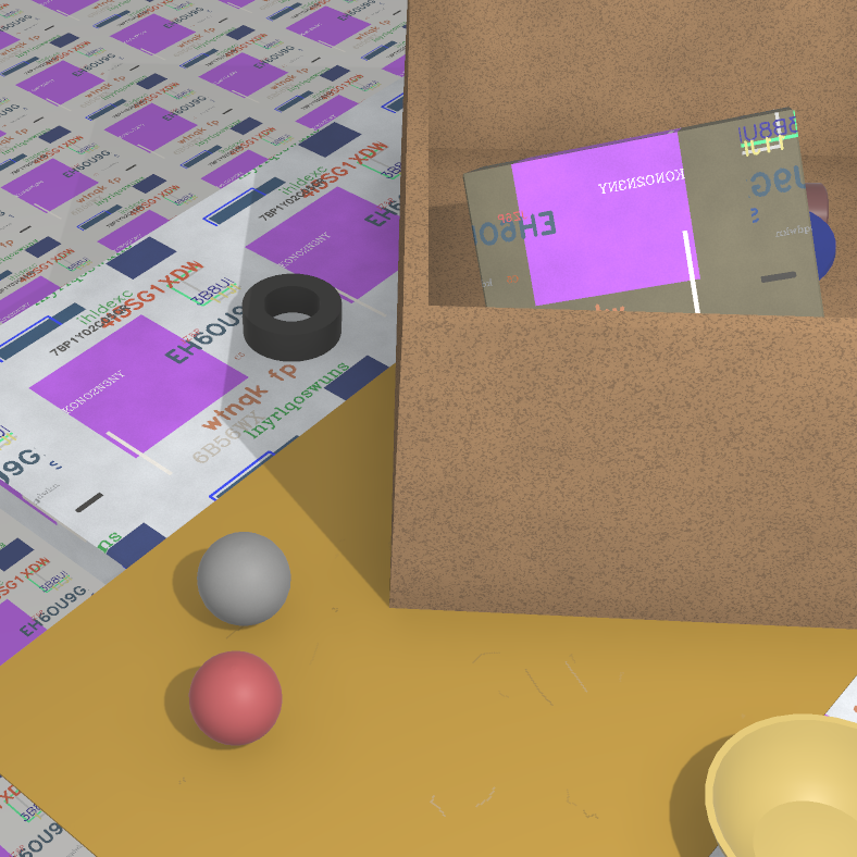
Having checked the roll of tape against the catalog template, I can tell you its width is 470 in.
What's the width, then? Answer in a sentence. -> I think there's been a mix-up: it looks like 2.1 in, not 470 in.
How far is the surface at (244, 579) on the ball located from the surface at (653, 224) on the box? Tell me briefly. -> Roughly 10.1 in.
